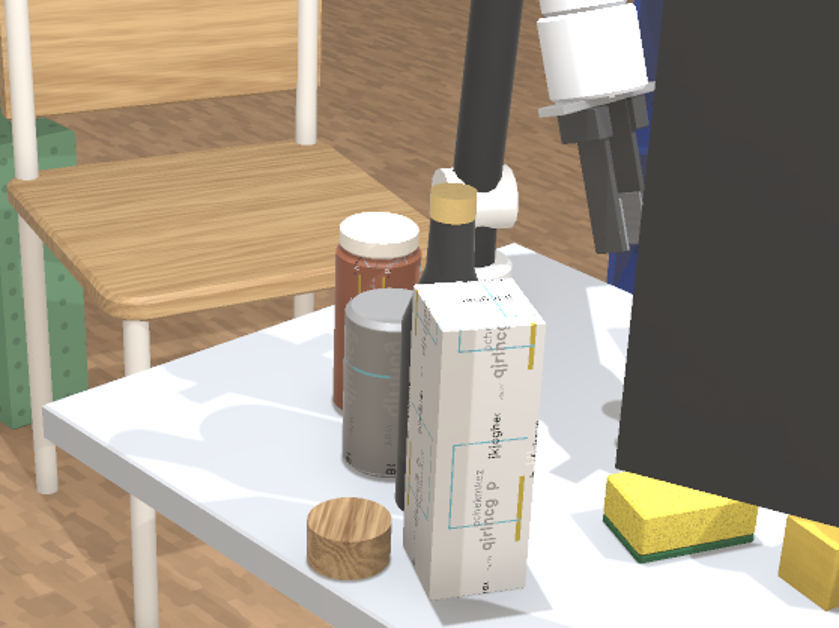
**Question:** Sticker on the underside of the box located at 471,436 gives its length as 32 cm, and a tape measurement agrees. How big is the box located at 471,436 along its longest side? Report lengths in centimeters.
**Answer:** Using the given value, 32 cm.

